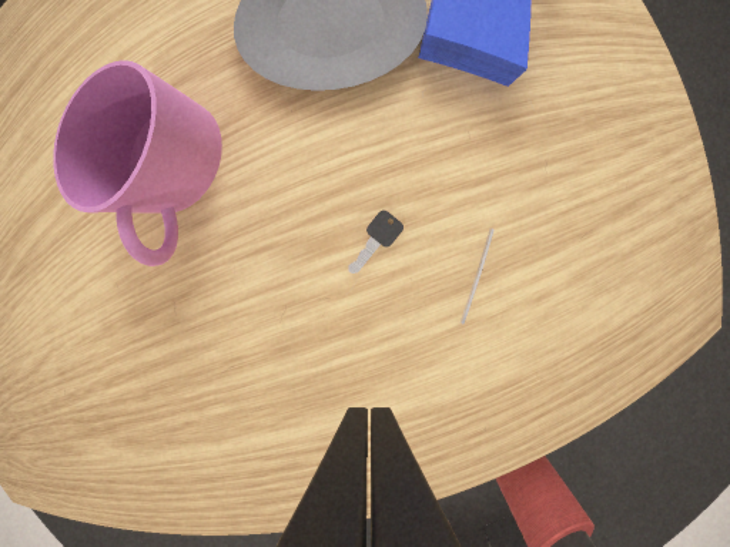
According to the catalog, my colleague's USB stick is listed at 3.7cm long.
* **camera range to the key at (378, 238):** 21.5cm
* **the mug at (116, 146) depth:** 18.2cm
